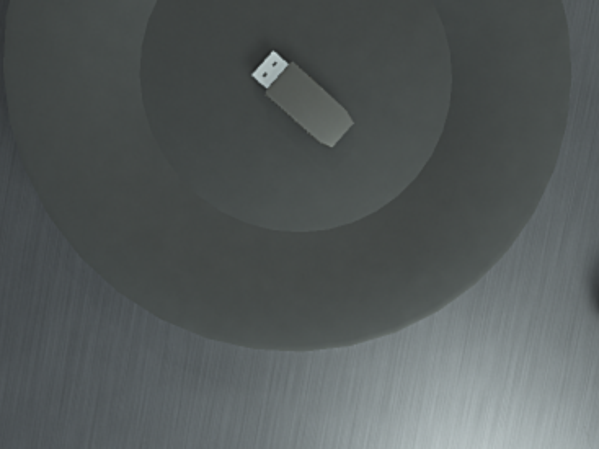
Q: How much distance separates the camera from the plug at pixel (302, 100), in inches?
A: roughly 11.4 inches
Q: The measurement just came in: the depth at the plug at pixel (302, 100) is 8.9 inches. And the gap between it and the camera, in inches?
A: 8.9 inches
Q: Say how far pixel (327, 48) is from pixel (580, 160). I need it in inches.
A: roughly 4 inches
